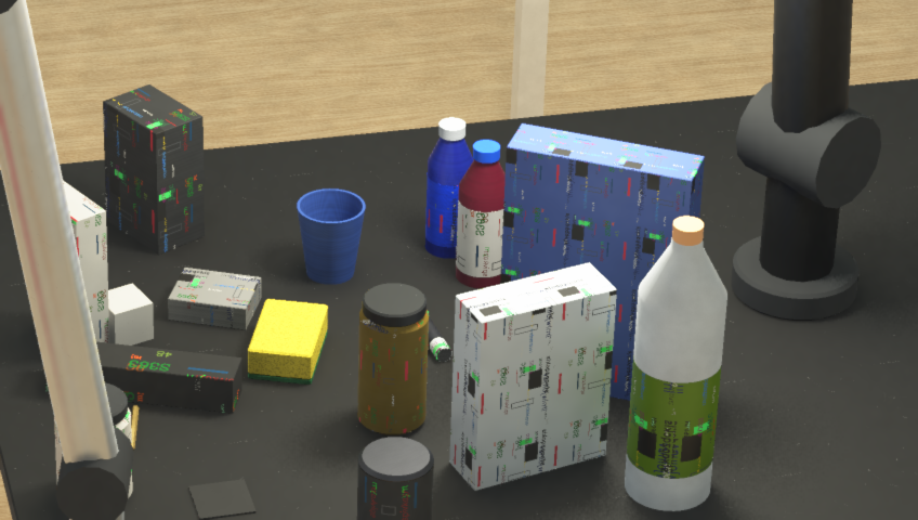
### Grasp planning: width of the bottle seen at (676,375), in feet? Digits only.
0.3

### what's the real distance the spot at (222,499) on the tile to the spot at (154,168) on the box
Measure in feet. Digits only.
1.7

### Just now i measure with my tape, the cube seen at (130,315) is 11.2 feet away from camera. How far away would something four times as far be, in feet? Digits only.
44.8

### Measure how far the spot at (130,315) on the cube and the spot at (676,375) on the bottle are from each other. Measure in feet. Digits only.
2.1

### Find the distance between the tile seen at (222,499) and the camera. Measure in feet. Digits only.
10.5

